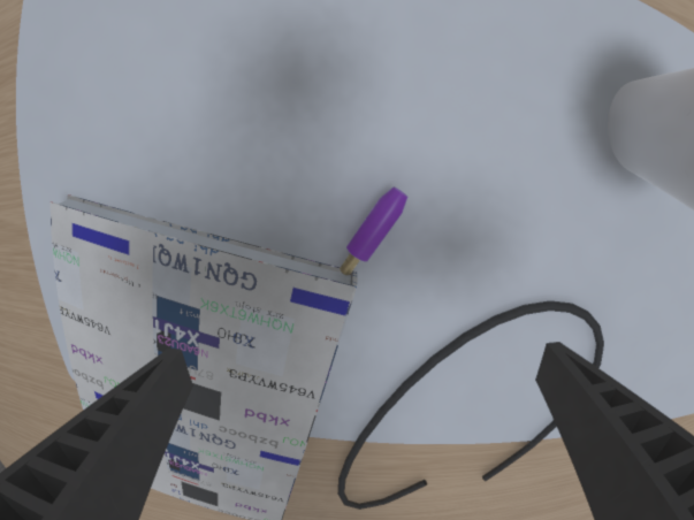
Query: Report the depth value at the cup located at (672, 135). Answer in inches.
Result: 3.5
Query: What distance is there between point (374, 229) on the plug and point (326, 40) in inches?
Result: 3.2
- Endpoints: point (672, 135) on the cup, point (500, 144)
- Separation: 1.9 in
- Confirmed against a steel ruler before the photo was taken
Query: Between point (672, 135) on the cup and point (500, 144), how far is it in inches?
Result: 1.9
